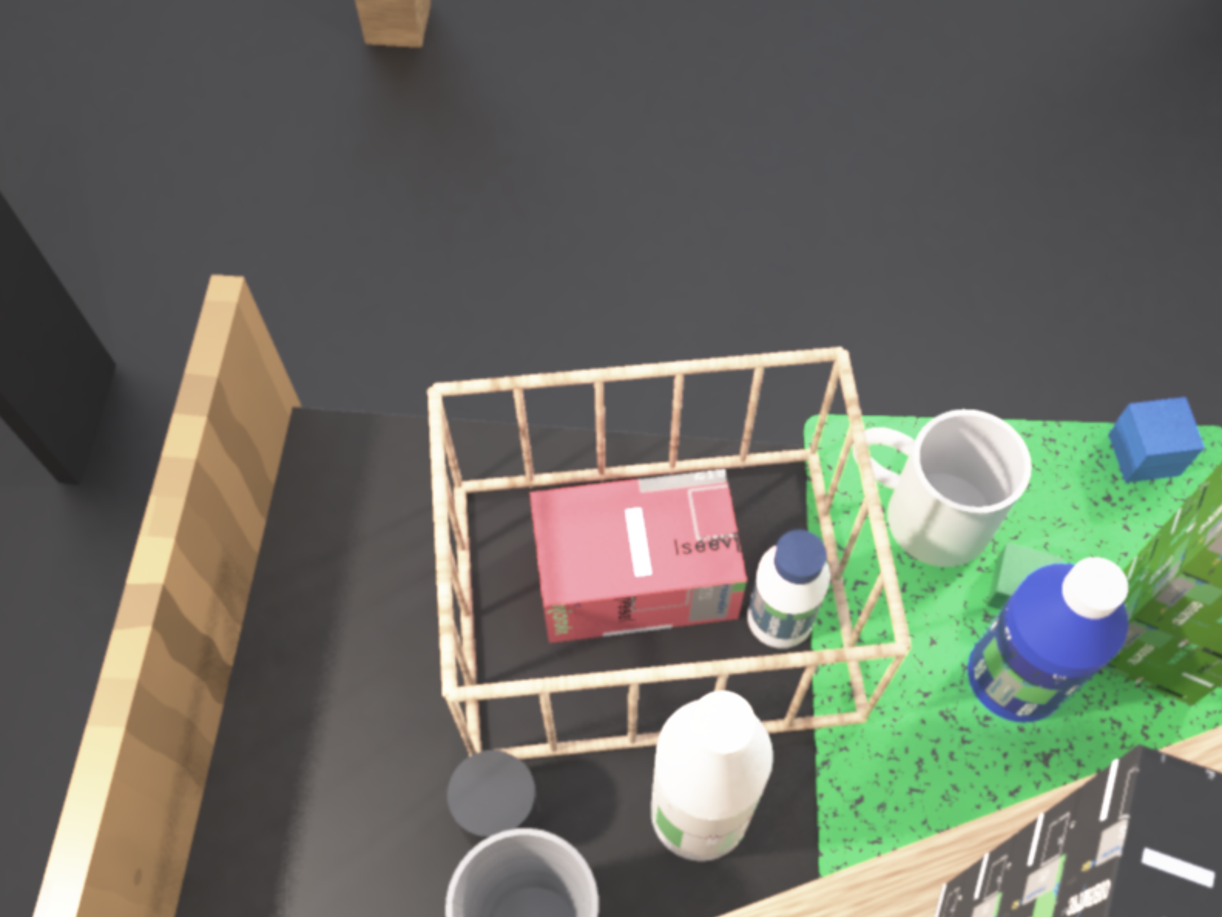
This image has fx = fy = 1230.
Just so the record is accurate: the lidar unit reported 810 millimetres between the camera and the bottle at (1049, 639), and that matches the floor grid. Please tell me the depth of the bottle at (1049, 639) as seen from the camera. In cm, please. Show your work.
Distance = 81.0 cm (given)
No estimate is needed, so the answer is 81.0 cm.
